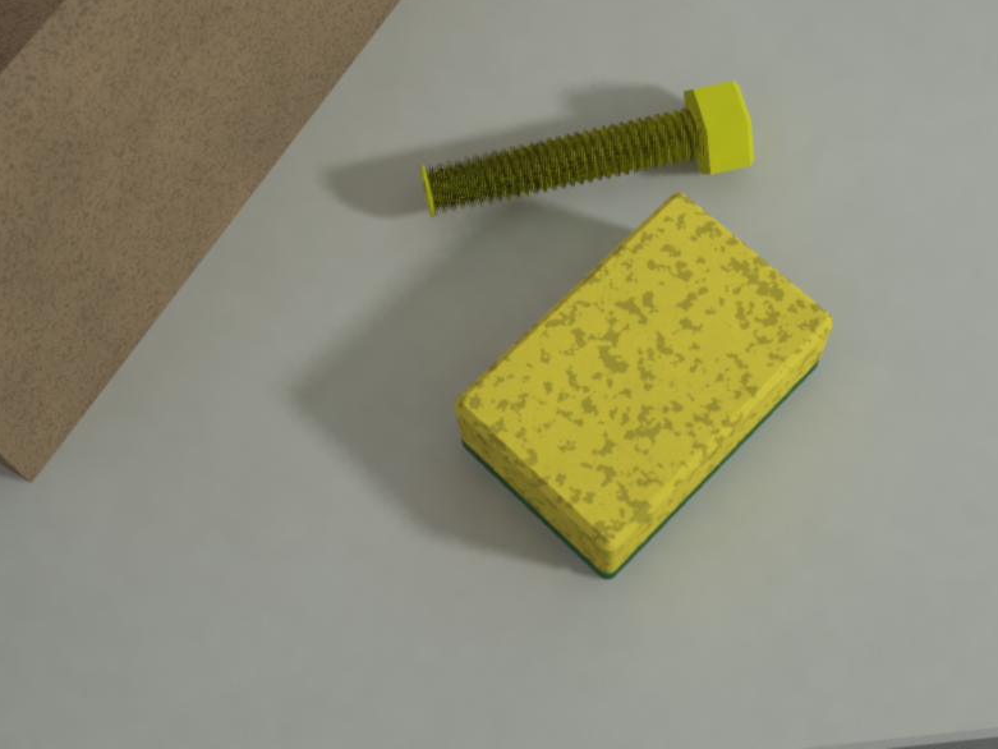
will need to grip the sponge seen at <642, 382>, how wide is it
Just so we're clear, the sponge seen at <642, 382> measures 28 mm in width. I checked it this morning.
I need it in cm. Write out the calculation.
Real size = 2.8 cm (as stated)
No estimate is needed, so the answer is 2.8 cm.
